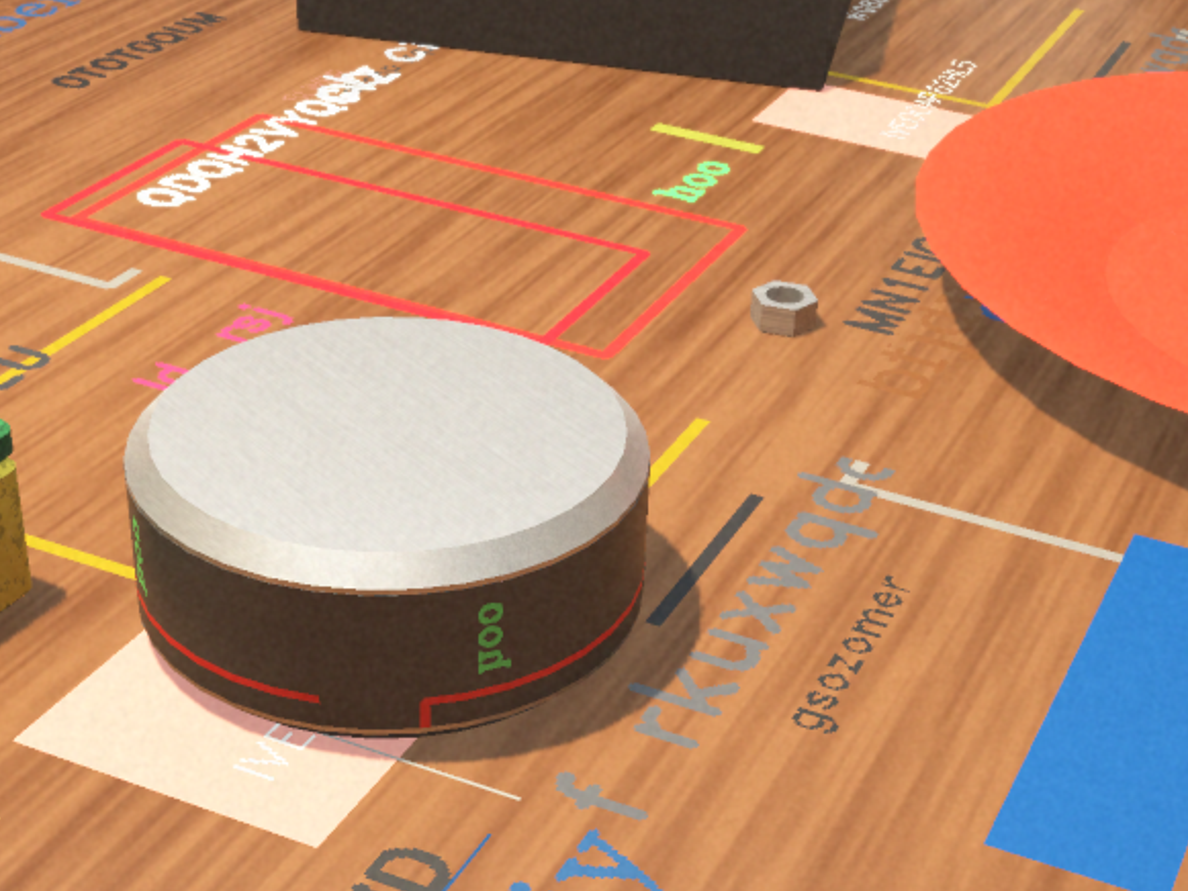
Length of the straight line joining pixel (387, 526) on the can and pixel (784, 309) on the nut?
15.7 centimetres
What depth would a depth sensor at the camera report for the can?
31.3 centimetres
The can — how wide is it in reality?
8 centimetres
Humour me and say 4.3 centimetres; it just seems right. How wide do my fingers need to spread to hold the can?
8 centimetres
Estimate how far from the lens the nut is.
44.8 centimetres
